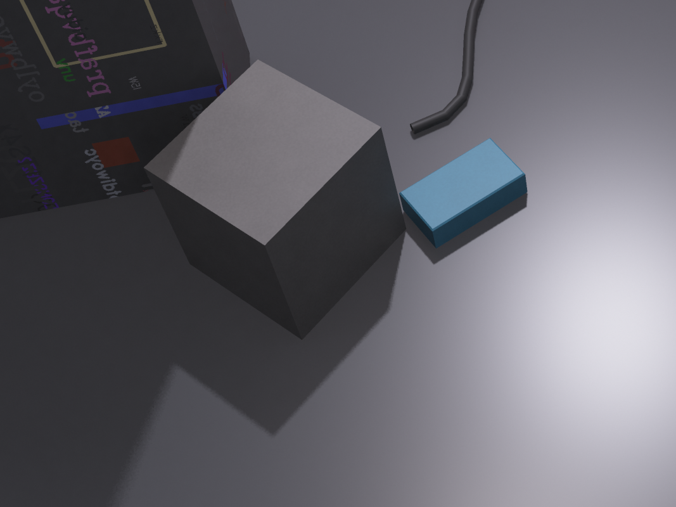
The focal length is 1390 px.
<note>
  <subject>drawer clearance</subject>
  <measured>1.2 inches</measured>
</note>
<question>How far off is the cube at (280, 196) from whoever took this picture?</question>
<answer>15.4 inches</answer>
